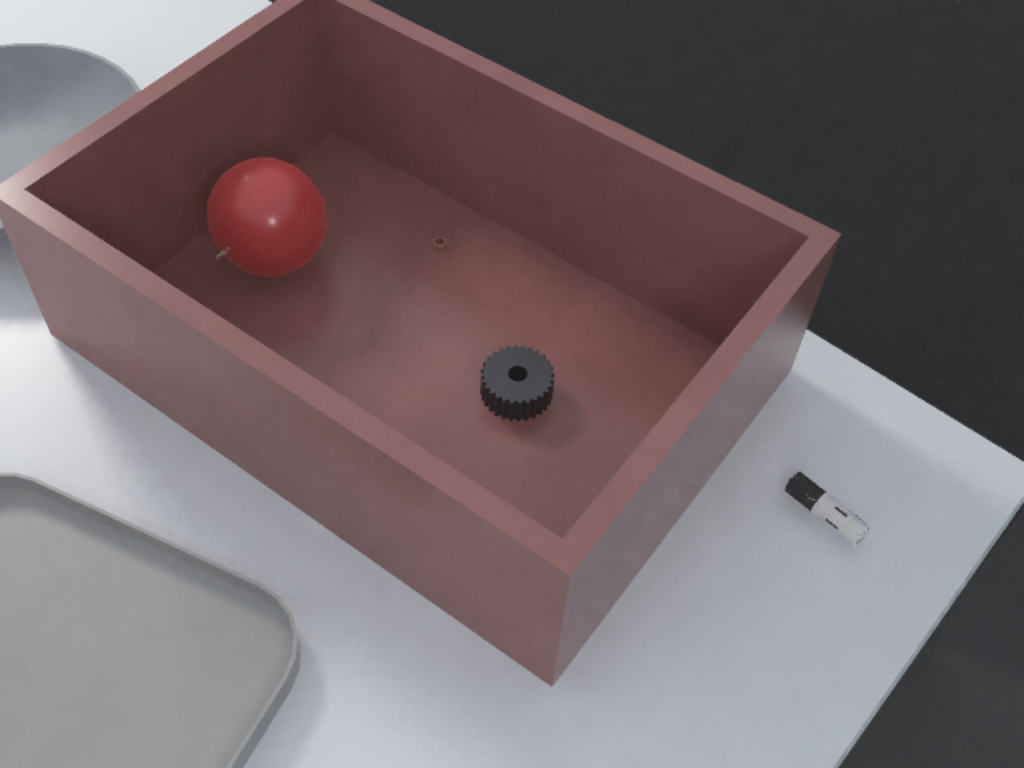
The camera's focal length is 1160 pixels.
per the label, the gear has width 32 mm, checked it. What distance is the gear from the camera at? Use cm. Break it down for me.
Actual size = 3.2 cm (given)
Edges: (480, 384), (552, 384)
Size in the image = 552 − 480 = 72 px
Depth = focal length × actual size / size in the image = 1160 × 3.2 / 72 = 51.6 cm
